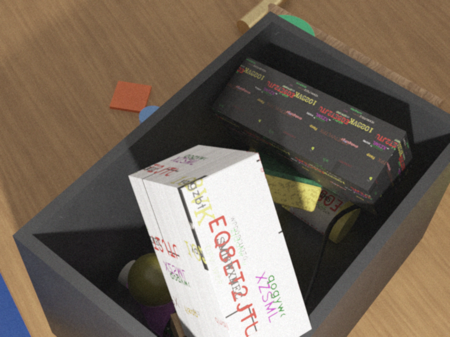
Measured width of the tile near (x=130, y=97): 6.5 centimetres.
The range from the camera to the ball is 99.9 centimetres.
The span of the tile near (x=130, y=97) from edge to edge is 6.5 centimetres.
